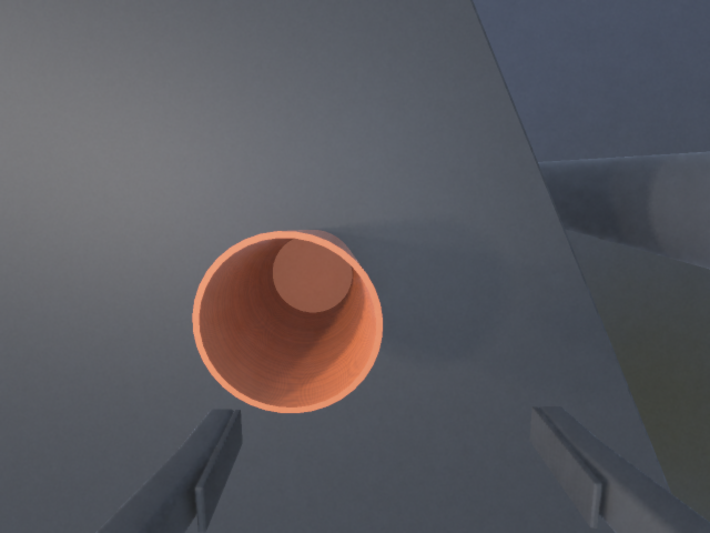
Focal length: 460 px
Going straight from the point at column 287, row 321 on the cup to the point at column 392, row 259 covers 8.3 cm.
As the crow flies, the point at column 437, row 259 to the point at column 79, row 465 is 31.4 cm.
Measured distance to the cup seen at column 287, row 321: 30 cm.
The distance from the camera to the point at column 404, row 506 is 35.7 cm.
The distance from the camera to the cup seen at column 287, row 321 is 30 cm.
